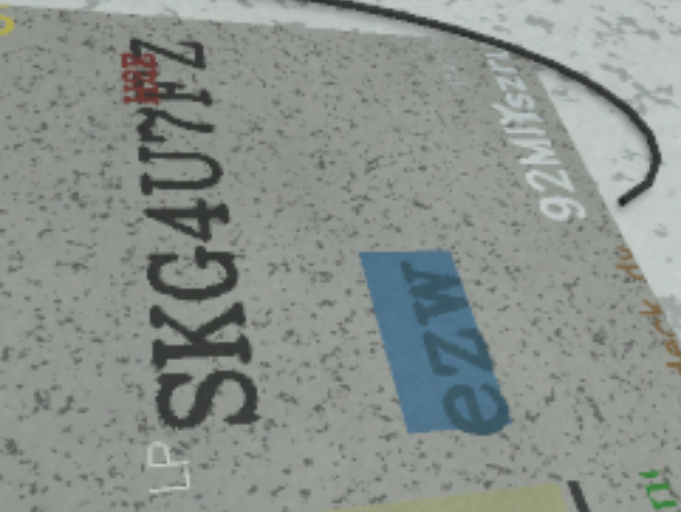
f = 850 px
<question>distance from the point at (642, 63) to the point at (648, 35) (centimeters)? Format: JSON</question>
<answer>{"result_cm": 2.6}</answer>
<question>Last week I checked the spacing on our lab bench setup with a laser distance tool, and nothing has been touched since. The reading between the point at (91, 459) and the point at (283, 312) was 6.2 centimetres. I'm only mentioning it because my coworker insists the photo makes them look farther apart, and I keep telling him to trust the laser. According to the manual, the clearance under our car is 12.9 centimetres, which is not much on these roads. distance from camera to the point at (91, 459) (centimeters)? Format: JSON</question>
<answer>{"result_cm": 19.1}</answer>
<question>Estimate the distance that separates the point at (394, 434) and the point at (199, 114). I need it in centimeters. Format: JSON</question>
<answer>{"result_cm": 12.9}</answer>
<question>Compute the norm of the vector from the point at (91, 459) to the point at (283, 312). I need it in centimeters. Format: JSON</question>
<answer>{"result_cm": 6.2}</answer>
